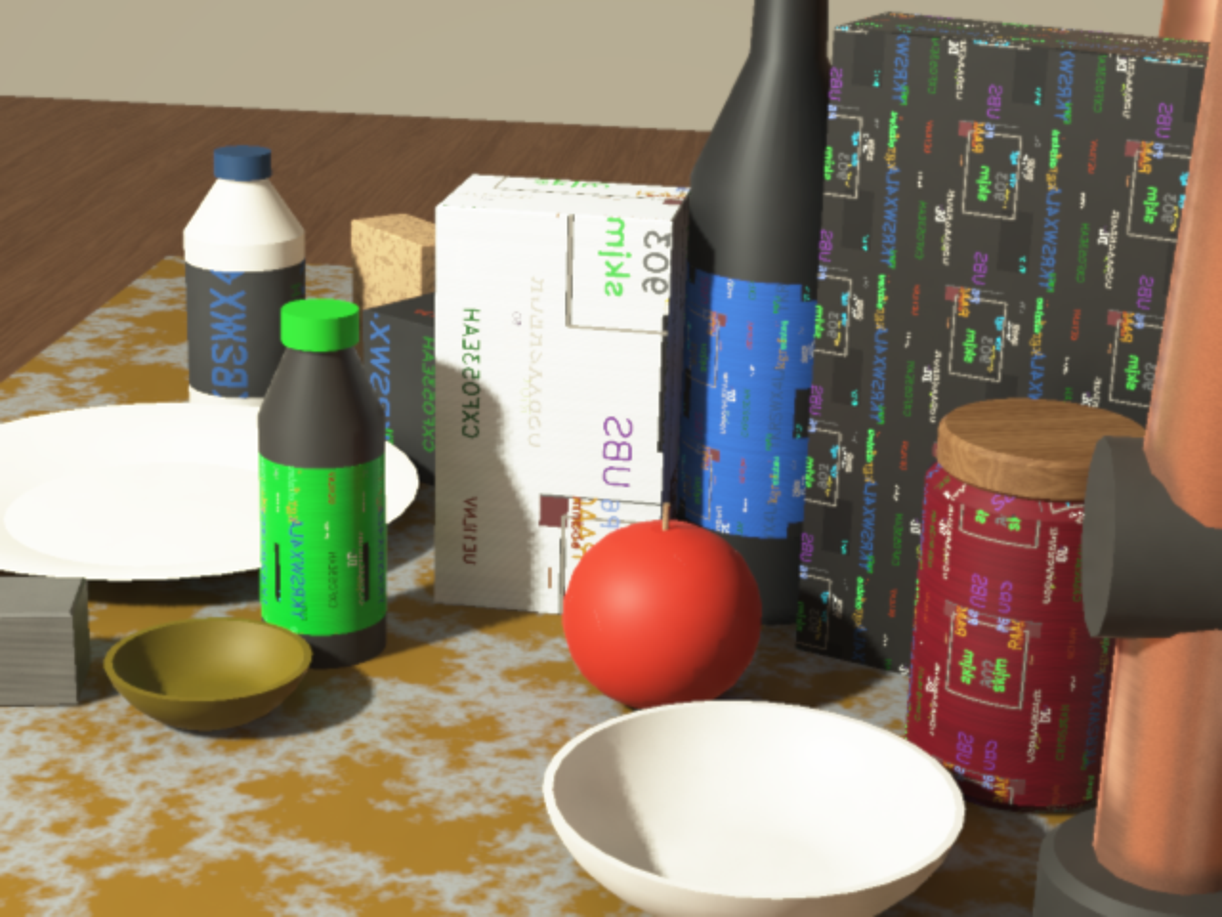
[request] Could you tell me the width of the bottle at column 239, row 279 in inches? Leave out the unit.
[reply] 2.4
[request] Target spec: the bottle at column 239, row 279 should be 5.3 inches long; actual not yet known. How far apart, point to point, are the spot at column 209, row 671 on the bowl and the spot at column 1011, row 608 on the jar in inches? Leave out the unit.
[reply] 12.5
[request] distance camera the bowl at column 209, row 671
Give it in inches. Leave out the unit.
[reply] 34.2
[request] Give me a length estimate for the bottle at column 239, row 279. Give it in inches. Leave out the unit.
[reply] 5.4
